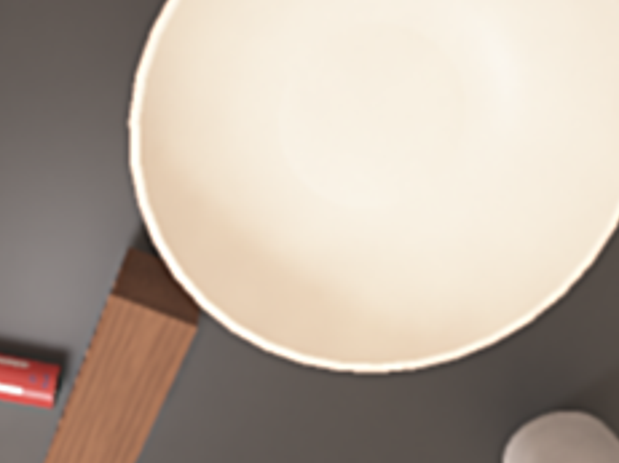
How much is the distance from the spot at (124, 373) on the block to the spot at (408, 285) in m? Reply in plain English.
Roughly 0.13 m.
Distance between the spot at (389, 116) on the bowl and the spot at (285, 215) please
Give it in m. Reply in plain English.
The distance is about 0.061 m.
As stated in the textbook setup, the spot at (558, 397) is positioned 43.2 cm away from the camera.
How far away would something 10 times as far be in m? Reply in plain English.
That would be 4.32 m.
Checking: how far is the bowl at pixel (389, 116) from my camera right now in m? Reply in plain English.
The depth is 0.37 m.
